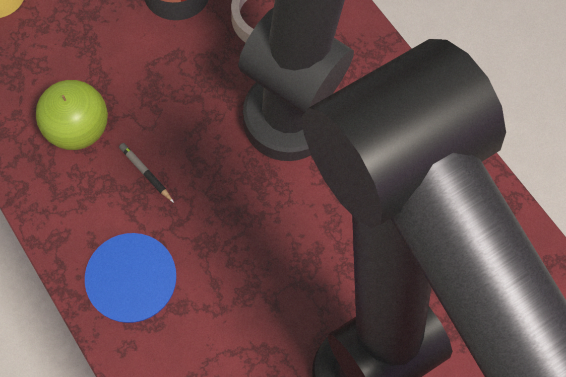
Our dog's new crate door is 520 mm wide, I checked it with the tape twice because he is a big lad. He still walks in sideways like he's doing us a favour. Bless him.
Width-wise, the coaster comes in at 103 mm.
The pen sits 885 mm from the camera.
